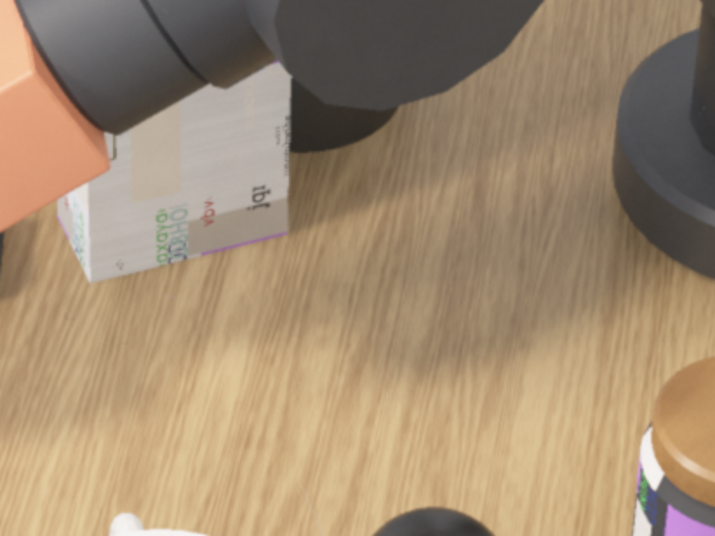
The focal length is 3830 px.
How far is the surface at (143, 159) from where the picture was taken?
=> 1.46 m
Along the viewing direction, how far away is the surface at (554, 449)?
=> 1.44 m
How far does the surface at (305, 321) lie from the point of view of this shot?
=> 1.48 m
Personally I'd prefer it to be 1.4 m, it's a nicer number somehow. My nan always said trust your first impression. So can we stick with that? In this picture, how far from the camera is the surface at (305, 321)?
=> 1.48 m
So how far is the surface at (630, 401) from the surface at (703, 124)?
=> 0.12 m
